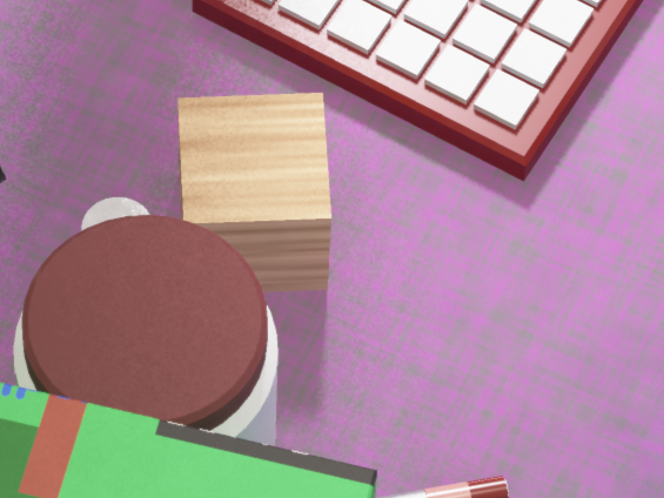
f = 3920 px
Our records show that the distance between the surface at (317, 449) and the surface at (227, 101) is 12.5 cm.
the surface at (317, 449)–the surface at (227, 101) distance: 12.5 cm.
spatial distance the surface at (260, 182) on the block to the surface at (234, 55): 9.8 cm.
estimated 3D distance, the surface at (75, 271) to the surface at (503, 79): 22.7 cm.
